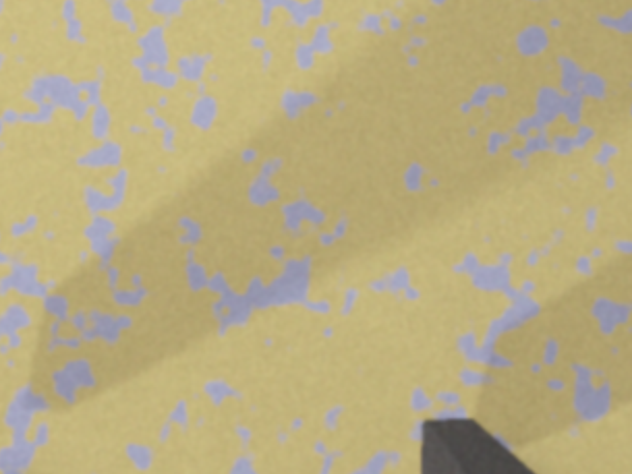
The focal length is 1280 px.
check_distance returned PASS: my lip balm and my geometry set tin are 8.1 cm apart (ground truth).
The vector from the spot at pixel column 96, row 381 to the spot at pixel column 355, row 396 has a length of 3.7 cm.
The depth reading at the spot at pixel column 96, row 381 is 18.4 cm.
